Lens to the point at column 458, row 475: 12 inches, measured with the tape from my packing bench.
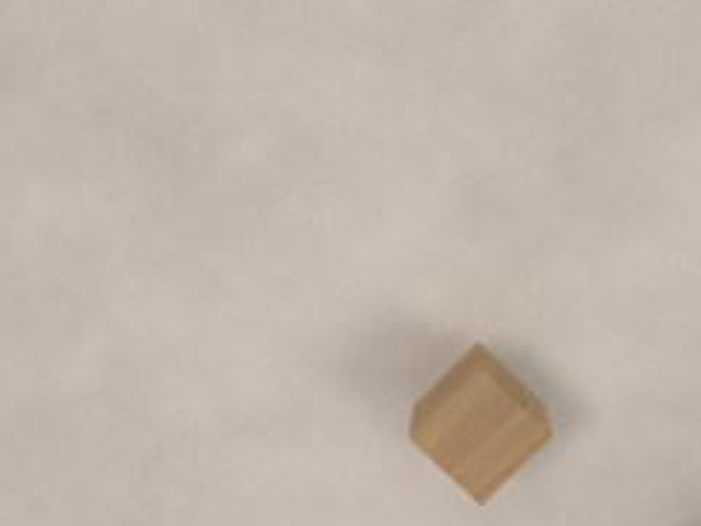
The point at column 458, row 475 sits 12 inches from the camera.
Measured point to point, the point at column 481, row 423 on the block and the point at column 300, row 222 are 3 inches apart.
